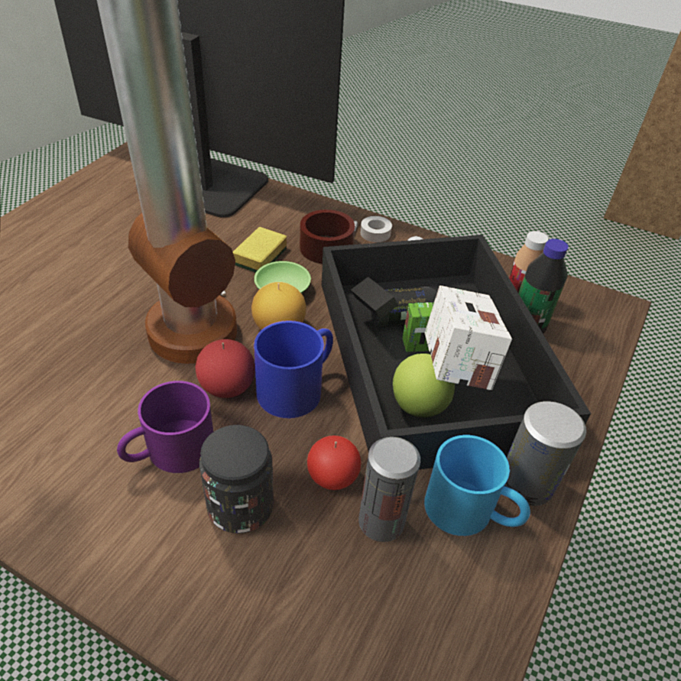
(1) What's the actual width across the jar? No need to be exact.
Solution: 7cm
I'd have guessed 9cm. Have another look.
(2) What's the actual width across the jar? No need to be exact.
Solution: 7cm
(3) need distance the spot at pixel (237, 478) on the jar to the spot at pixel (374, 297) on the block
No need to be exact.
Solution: 38cm
